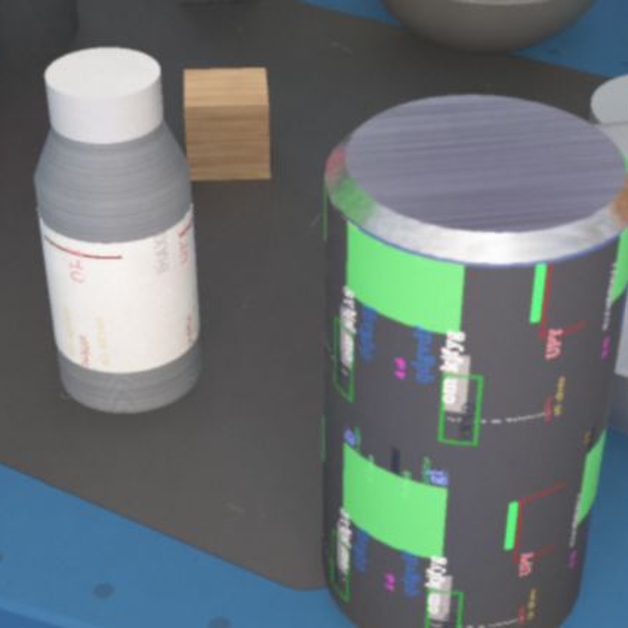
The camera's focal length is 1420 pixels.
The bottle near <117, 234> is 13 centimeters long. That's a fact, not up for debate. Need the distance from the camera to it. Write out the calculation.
True size ≈ 13.0 cm (given)
Opposite edges: (96, 50), (141, 410)
Size in the image = √((141 - 96)² + (410 - 50)²) = 363 px
Depth = focal length · true size / size in the image = 1420 · 13.0 / 363 = 50.9 cm
